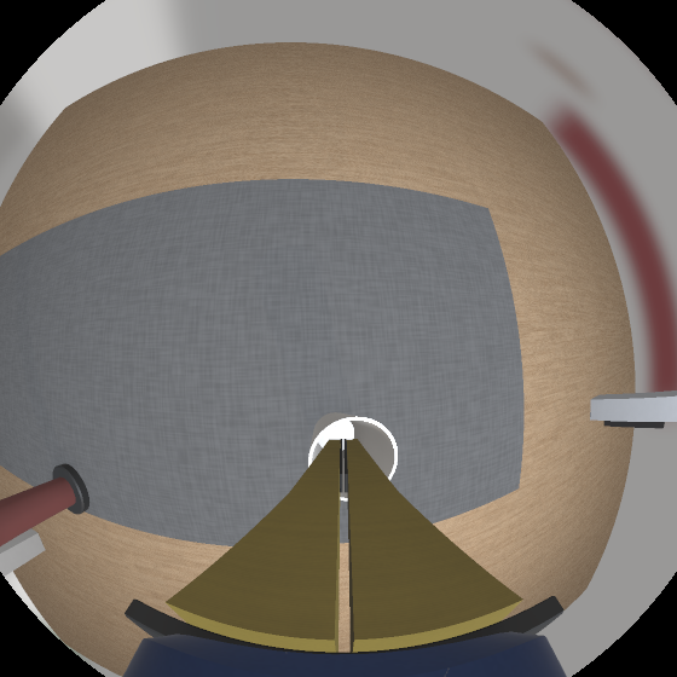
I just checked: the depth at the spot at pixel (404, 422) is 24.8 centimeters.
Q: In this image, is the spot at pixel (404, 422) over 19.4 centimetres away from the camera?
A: yes
